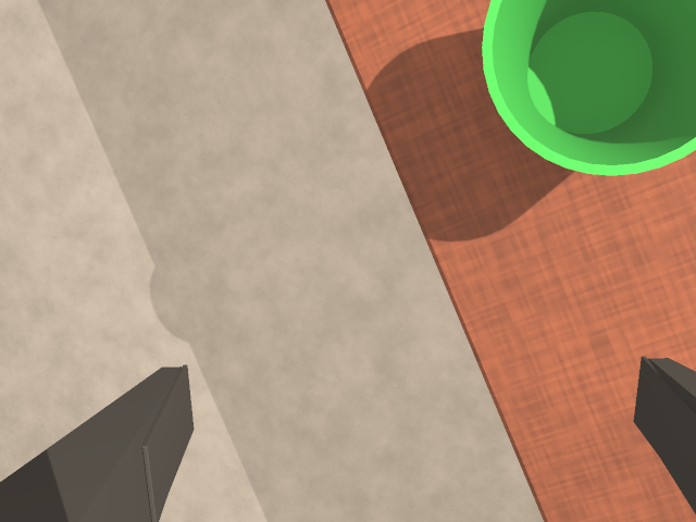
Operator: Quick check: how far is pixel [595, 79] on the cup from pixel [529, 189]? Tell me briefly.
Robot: Close to 5 cm.
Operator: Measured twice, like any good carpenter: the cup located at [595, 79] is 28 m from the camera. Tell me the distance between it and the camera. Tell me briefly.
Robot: Roughly 28 cm. The 28 m figure must have the wrong number or unit.
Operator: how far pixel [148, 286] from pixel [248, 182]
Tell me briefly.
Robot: Around 28 cm.
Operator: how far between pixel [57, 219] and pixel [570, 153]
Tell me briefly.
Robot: That's roughly 125 cm.
